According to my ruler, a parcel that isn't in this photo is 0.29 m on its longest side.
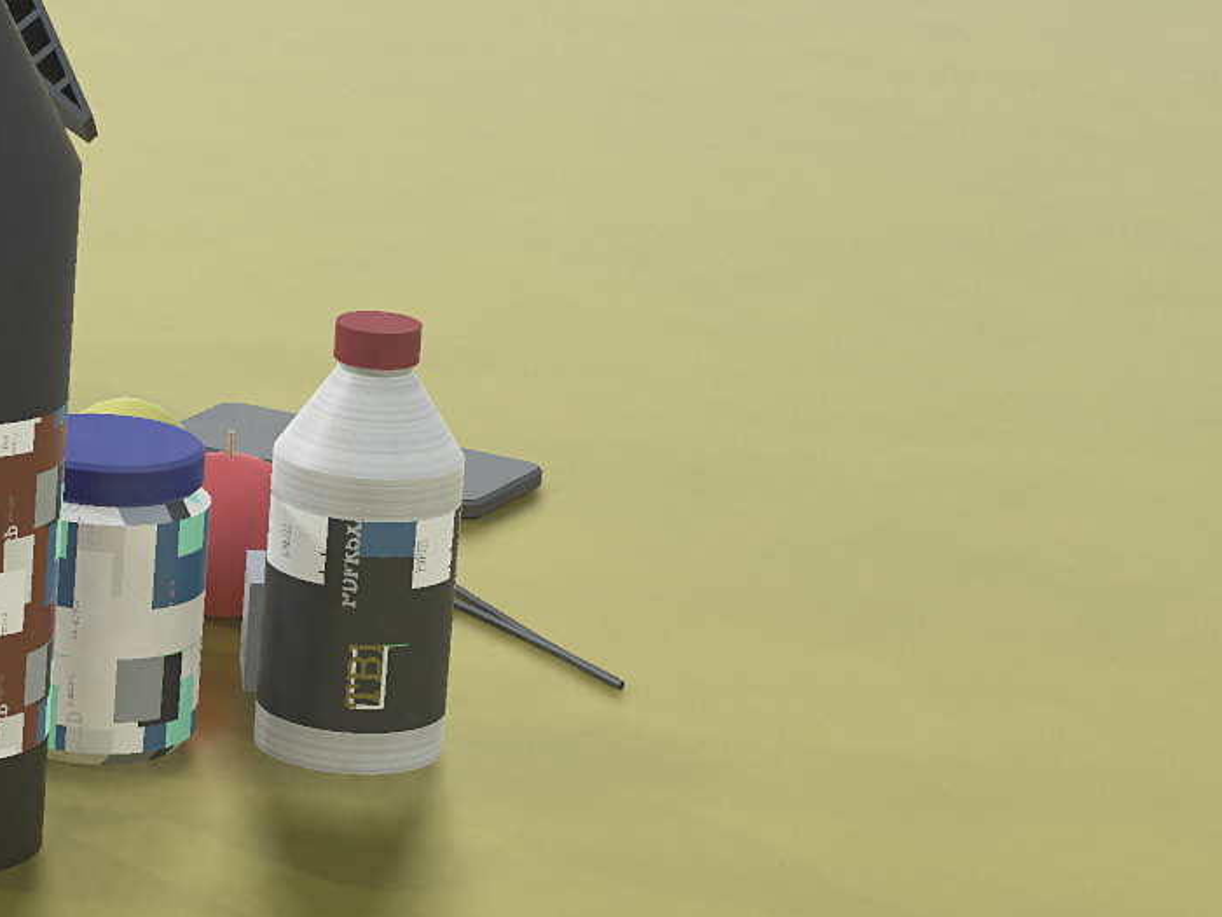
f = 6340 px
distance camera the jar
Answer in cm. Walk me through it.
True span: about 12.1 cm
Edge pixels: (121, 762), (141, 419)
Apparent span = sqrt((141 - 121)^2 + (762 - 419)^2) = 344 px
Depth = focal length * true span / apparent span = 6340 * 12.1 / 344 = 223.0 cm
